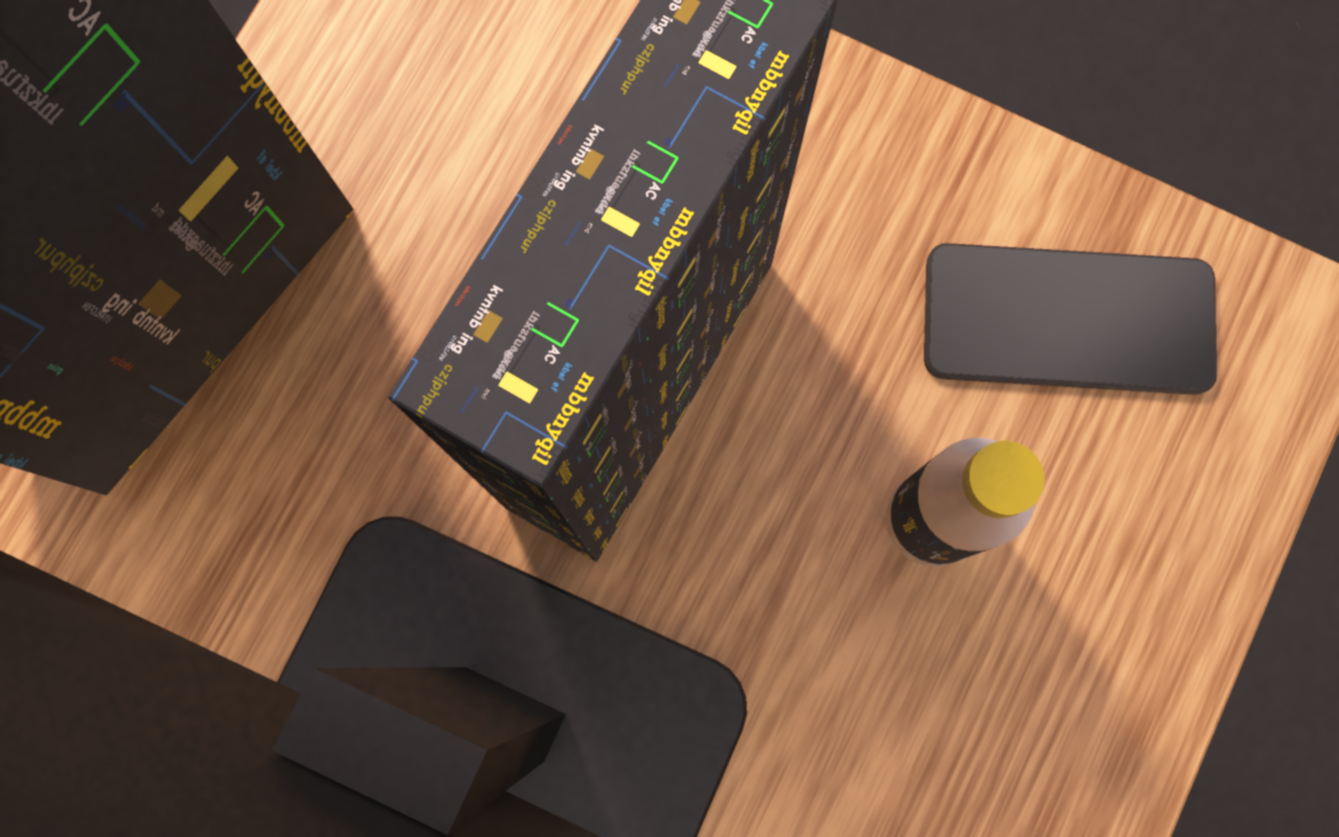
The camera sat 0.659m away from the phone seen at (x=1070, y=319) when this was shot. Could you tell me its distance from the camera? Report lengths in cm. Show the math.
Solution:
Depth: about 65.9 cm (your figure)
So the depth is 65.9 cm.
